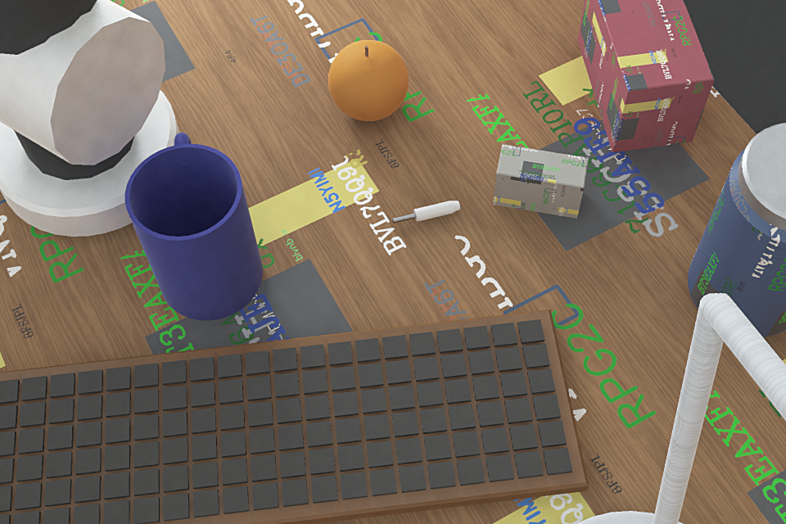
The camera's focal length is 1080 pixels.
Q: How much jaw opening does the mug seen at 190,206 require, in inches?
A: About 2.9 inches.
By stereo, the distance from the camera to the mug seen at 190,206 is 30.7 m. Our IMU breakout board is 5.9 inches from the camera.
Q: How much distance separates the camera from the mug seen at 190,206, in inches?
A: About 30.7 inches, going by the photo. Is 30.7 m a typo?
